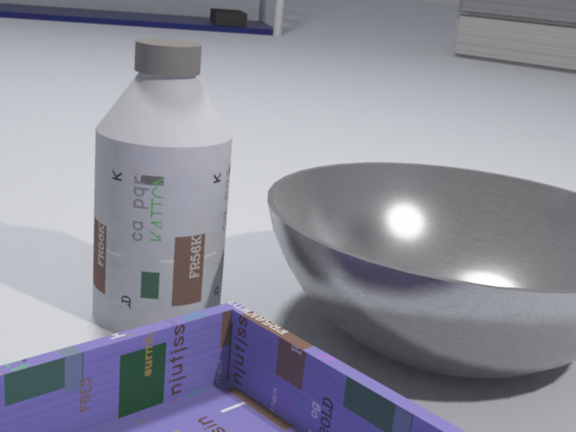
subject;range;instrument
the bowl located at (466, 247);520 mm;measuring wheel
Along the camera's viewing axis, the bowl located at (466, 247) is 520 mm out.
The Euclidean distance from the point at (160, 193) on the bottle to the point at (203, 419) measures 113 mm.
